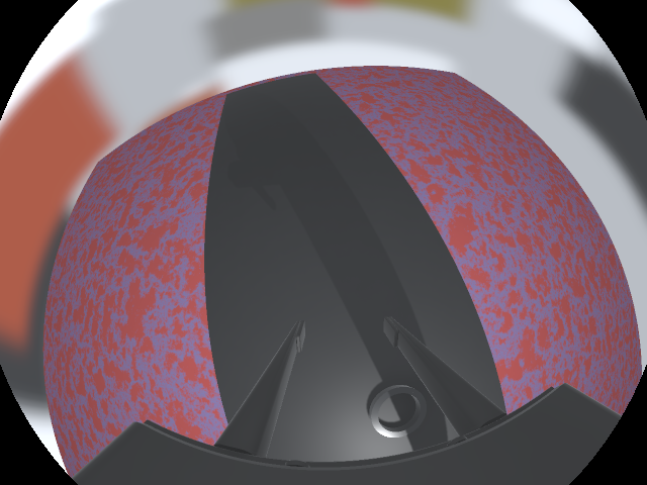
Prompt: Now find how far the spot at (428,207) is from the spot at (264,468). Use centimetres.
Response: Estimated: 169 cm.

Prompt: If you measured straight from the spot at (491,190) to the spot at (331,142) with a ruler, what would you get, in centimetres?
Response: ~182 cm

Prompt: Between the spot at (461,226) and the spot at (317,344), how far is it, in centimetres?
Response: 149 cm or so.

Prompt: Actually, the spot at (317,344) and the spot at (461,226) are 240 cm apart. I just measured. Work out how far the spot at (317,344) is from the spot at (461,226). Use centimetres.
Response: Straight line: 240 cm.

